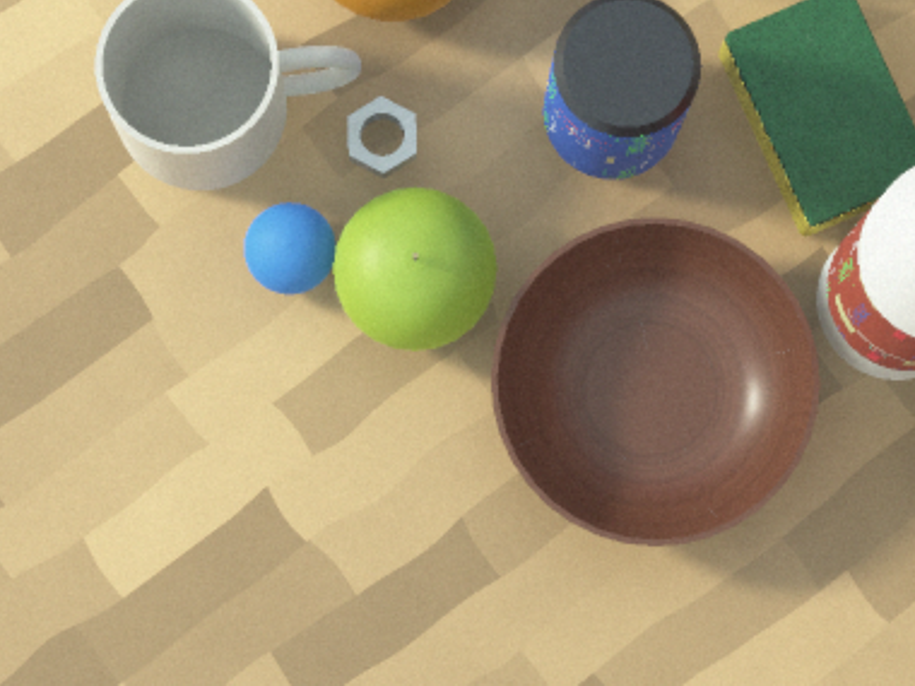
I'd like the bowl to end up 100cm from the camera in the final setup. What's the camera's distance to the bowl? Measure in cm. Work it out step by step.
Actual size ≈ 15.1 cm
Opposite edges: (539, 266), (771, 498)
Apparent size = √((771 - 539)² + (498 - 266)²) = 328 px
Focal length ≈ 3270 px
Depth = focal length × actual size / apparent size = 3270 × 15.1 / 328 = 150.5 cm
